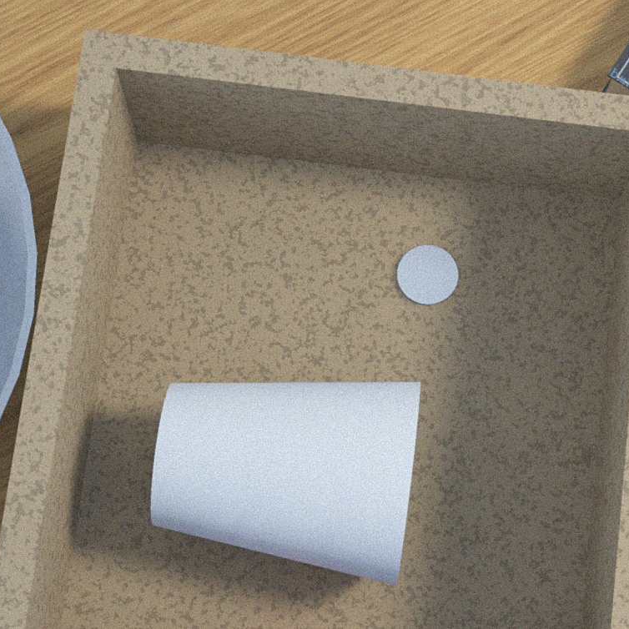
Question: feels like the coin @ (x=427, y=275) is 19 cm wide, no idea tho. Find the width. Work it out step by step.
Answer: Distance: about 67.0 cm
Endpoints: (406, 253), (449, 296)
Size in the image = sqrt((449 - 406)^2 + (296 - 253)^2) = 61 px
Focal length: about 1880 px
True size = distance * size in the image / focal length = 67.0 * 61 / 1880 = 2.2 cm
